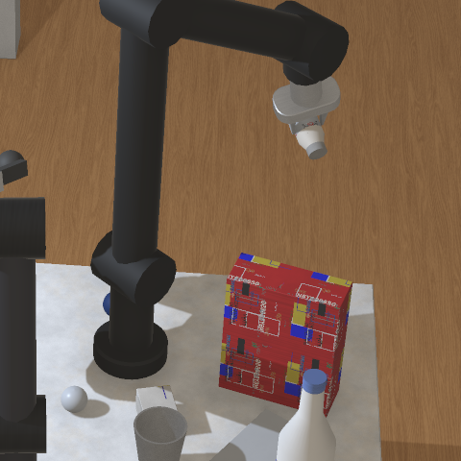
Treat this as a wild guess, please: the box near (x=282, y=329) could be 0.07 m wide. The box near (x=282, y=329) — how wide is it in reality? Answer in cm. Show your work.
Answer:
Depth ≈ 280.8 cm
Edges: (224, 319), (343, 350)
Span in the image = √((343 - 224)² + (350 - 319)²) = 123 px
Focal length ≈ 1930 px
Actual span = depth × span in the image / focal length = 280.8 × 123 / 1930 = 17.9 cm
